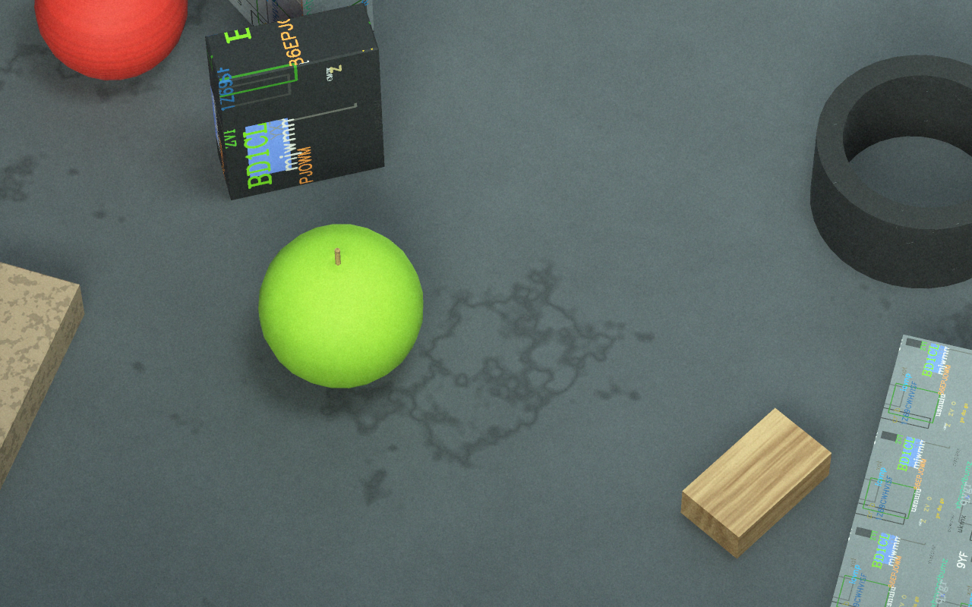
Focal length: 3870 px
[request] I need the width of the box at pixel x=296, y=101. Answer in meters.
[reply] About 0.08 meters
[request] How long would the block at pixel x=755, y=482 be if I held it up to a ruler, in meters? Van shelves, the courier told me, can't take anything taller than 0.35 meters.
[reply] About 0.06 meters
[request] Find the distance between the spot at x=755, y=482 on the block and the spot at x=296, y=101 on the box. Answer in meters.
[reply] About 0.28 meters
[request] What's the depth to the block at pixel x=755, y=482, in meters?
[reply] About 1.72 meters
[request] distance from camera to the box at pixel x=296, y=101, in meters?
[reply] About 1.78 meters
